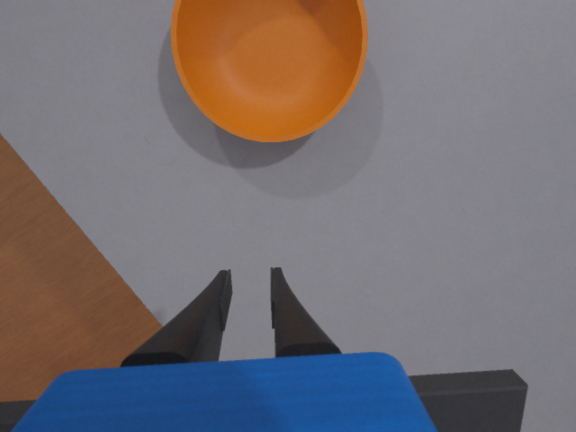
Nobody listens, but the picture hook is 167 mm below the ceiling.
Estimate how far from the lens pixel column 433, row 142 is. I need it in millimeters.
approximately 232 mm
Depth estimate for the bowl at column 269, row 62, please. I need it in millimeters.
approximately 215 mm
